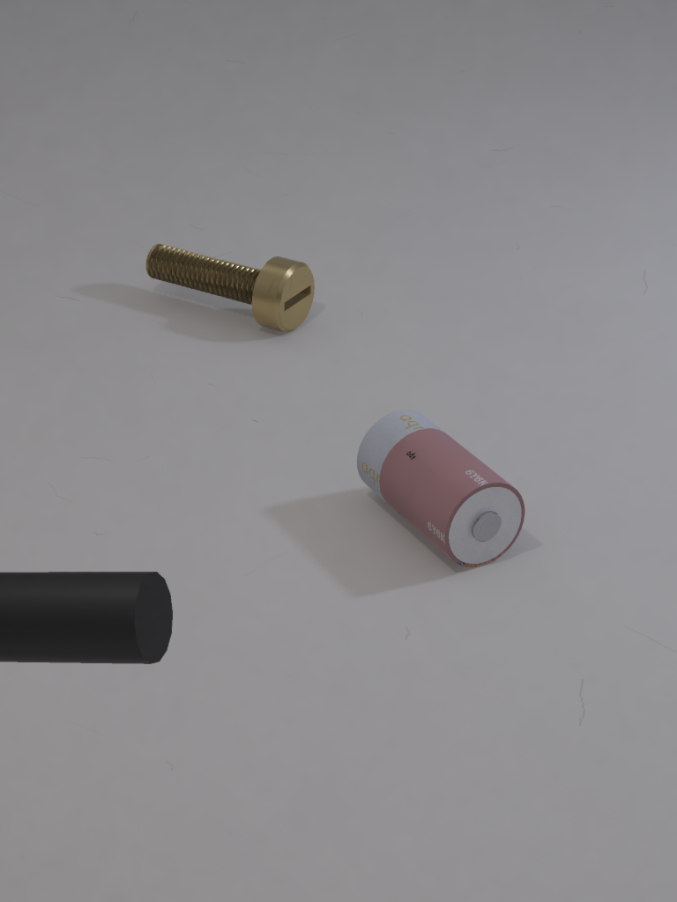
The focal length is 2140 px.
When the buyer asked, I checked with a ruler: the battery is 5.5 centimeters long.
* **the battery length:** 5.5 centimeters
